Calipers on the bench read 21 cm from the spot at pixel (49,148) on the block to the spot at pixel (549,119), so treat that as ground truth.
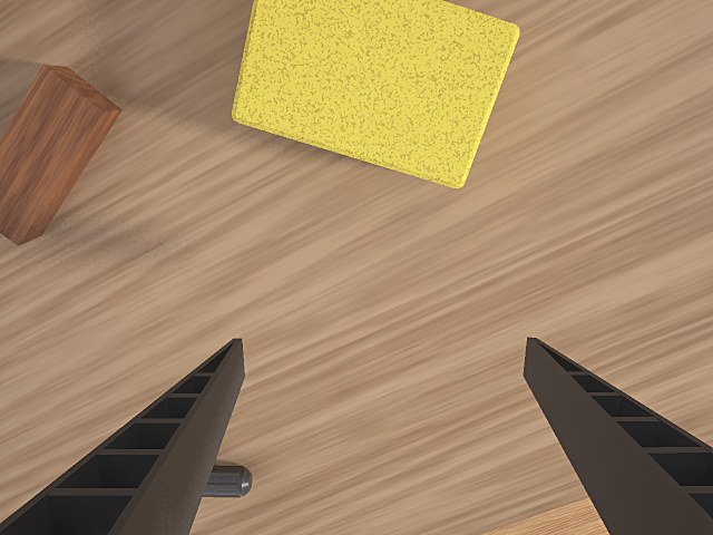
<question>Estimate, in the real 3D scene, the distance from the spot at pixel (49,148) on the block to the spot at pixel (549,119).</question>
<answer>It comes to 21 cm.</answer>
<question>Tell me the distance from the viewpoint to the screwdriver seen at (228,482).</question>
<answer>The depth is 27 cm.</answer>
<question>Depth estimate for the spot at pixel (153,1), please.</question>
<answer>20 cm from the camera.</answer>
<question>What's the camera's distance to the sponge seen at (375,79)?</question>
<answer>17 cm.</answer>
